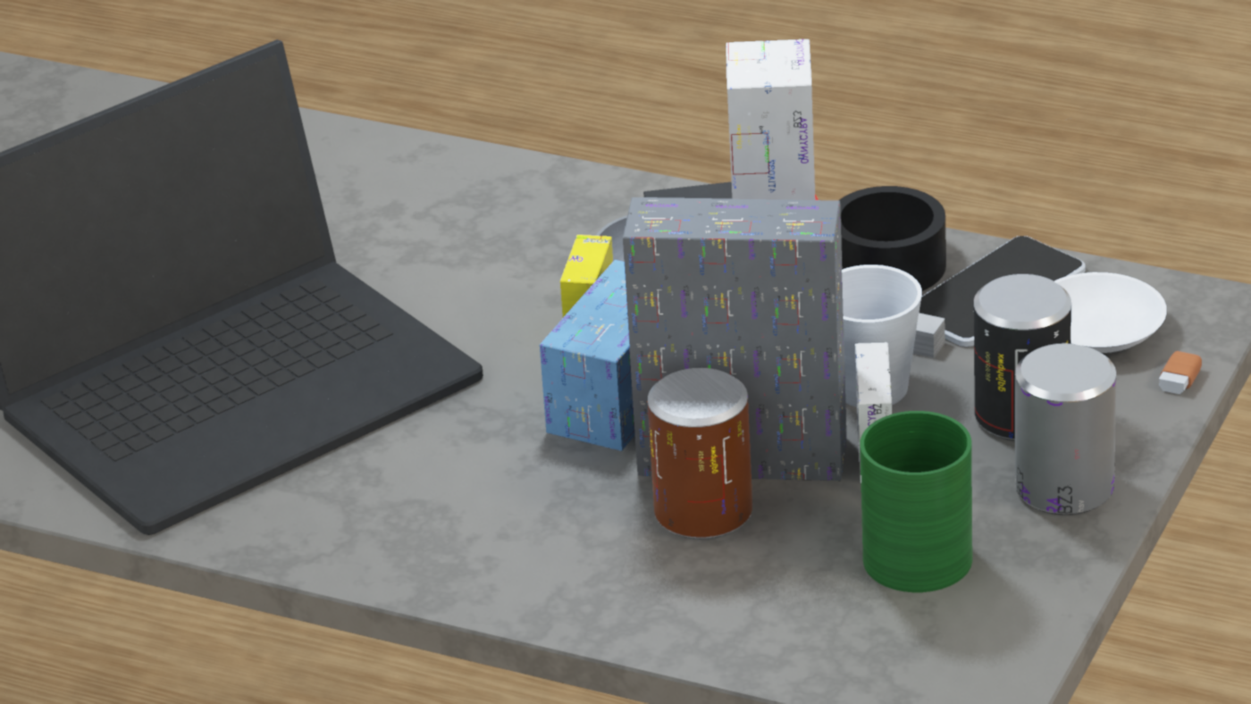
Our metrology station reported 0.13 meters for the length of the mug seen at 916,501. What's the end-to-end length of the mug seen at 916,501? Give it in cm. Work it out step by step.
True size = 13.0 cm, as given
Answer: 13.0 cm
